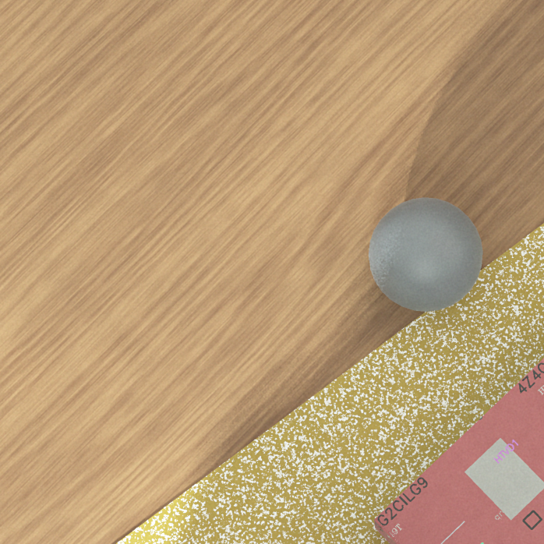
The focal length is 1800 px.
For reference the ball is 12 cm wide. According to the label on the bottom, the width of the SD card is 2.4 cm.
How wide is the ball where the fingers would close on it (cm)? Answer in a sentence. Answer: The ball measures 12 cm across.
